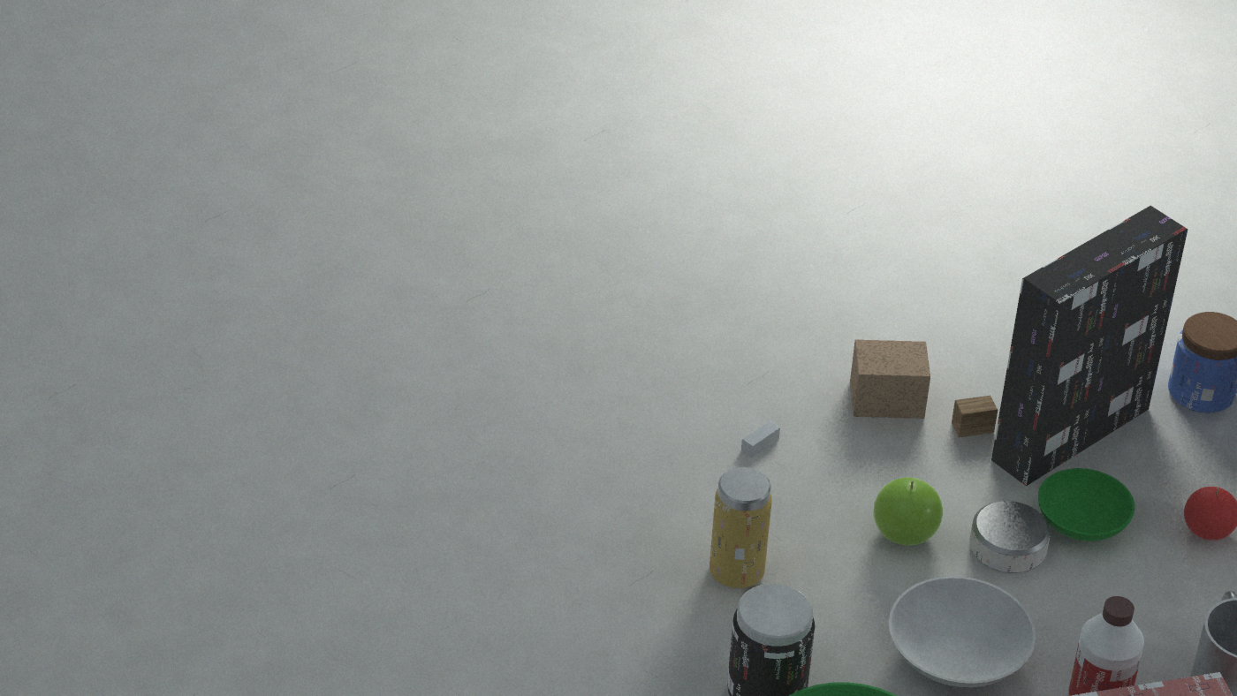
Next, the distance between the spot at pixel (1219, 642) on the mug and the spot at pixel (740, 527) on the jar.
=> About 0.52m apart.
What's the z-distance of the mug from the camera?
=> Depth: 2.88m.
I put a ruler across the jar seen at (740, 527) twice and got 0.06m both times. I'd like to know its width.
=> 0.06m
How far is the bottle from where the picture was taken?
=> It's 2.86m away.
